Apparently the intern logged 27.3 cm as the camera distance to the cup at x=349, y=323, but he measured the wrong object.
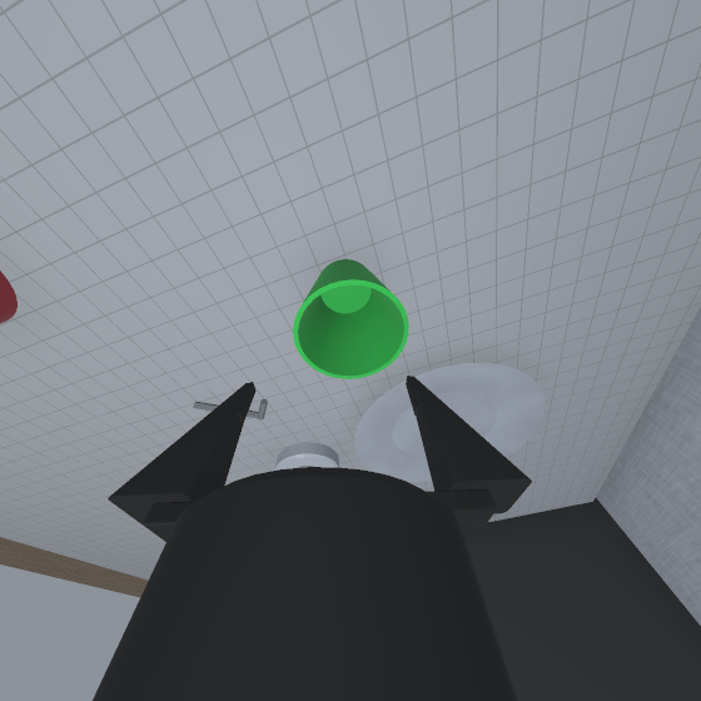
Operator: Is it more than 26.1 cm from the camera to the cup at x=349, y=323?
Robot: No.
